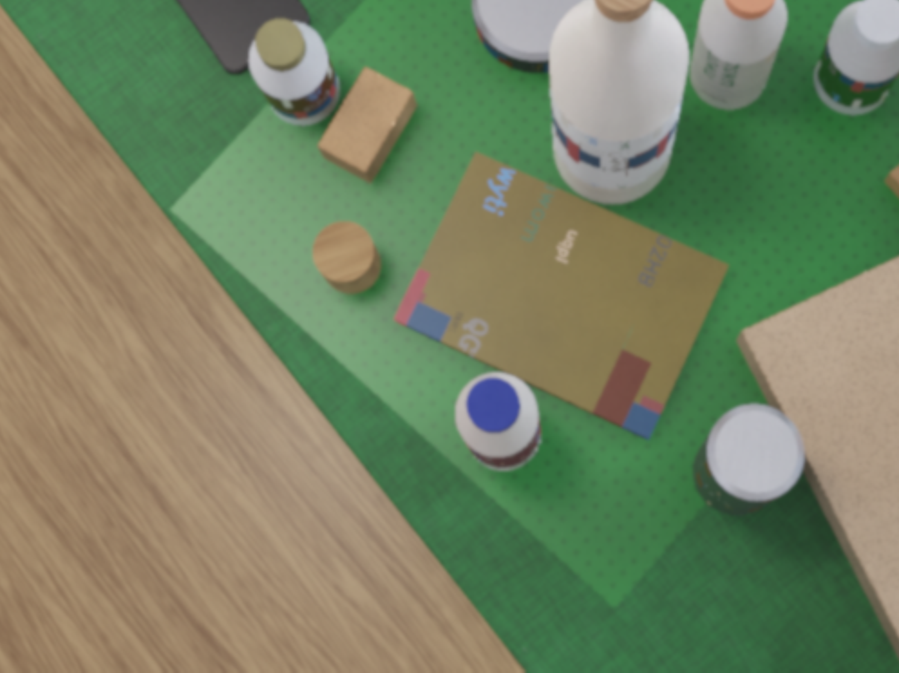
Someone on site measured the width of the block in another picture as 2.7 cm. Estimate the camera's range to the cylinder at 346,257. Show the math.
Real size: about 3.6 cm
Edge pixels: (323, 273), (371, 241)
Size in the image = sqrt((371 - 323)^2 + (273 - 241)^2) = 58 px
Focal length: about 1770 px
Distance = focal length * real size / size in the image = 1770 * 3.6 / 58 = 109.9 cm
